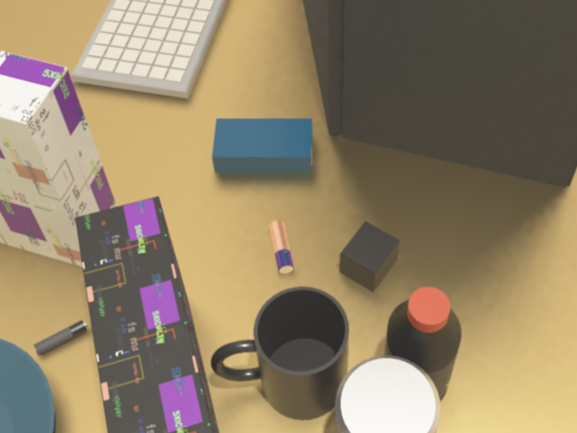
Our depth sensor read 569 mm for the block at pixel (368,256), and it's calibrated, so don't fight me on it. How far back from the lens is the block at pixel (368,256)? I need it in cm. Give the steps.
Distance from the camera = 56.9 cm, as given
Answer: 56.9 cm
